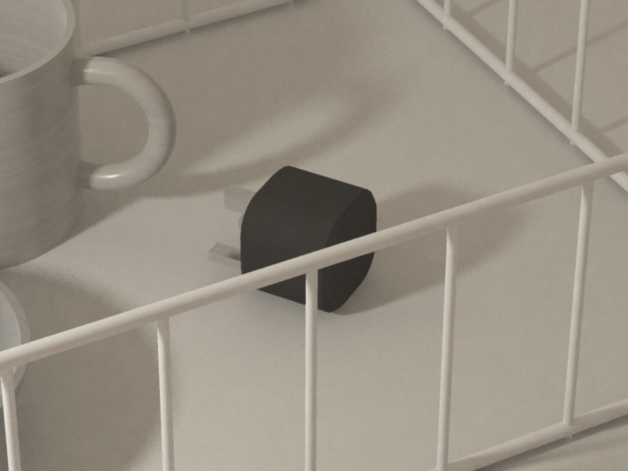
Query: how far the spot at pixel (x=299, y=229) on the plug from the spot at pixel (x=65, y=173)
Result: In the real scene, the spot at pixel (x=299, y=229) on the plug and the spot at pixel (x=65, y=173) are separated by 10 cm, point to point.
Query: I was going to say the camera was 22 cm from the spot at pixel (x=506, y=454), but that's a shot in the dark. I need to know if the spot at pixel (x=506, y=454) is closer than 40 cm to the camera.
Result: no
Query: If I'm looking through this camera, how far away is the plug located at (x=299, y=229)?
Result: The plug located at (x=299, y=229) sits 87 cm from the camera.
